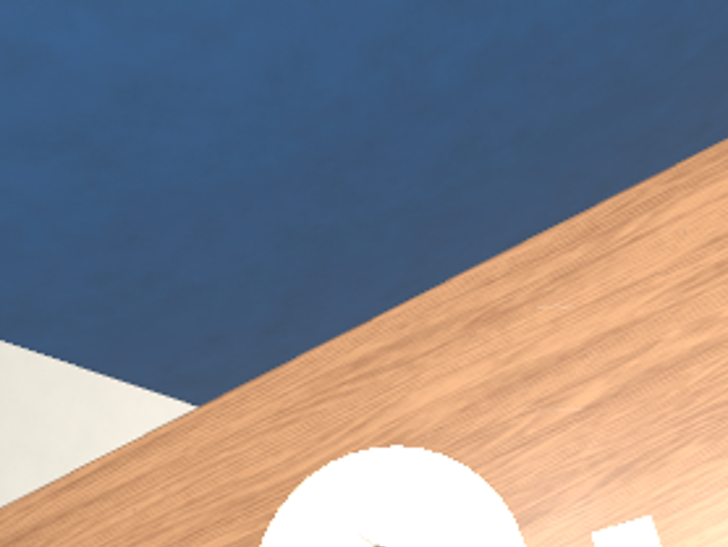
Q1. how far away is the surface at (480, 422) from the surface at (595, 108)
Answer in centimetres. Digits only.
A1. 76

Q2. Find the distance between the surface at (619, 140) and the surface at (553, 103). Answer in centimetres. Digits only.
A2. 19.5

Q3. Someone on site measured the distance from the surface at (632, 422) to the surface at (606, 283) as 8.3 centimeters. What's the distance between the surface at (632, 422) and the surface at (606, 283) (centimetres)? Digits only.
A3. 8.3

